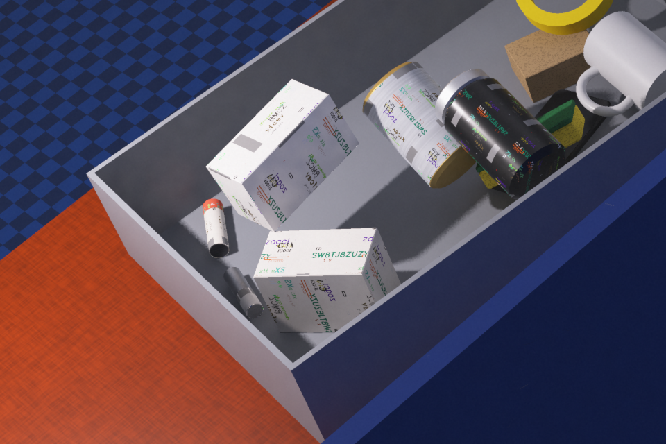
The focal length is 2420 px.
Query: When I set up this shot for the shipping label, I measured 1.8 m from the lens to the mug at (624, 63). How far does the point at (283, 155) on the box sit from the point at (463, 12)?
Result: Roughly 0.29 m
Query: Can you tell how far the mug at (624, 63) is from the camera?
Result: 1.8 m
